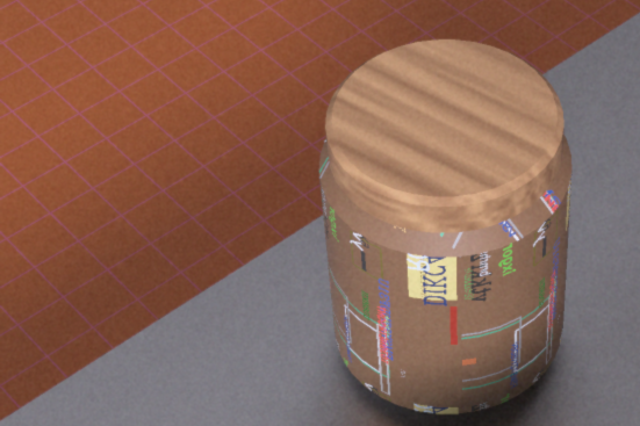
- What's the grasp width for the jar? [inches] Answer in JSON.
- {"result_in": 2.9}
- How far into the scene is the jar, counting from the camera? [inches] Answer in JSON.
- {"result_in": 19.4}
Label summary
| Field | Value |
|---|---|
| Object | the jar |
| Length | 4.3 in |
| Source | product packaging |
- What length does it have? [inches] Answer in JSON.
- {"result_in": 4.3}
